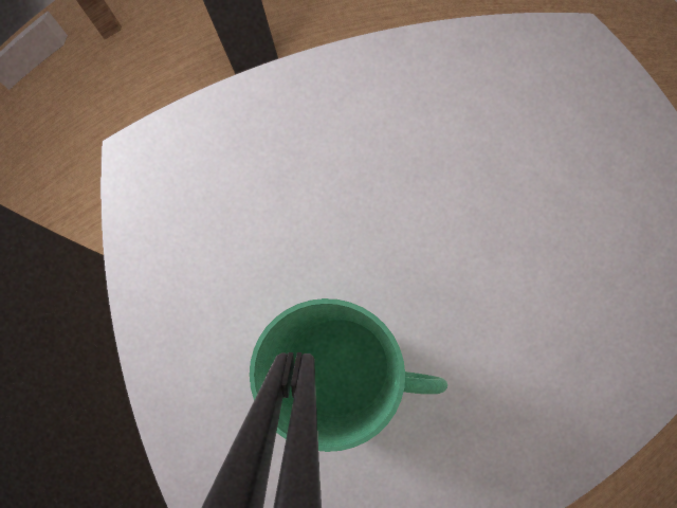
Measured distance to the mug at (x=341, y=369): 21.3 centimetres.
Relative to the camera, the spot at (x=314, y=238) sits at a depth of 24.3 centimetres.
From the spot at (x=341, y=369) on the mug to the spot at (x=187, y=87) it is 110.6 centimetres.
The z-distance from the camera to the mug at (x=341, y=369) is 21.3 centimetres.
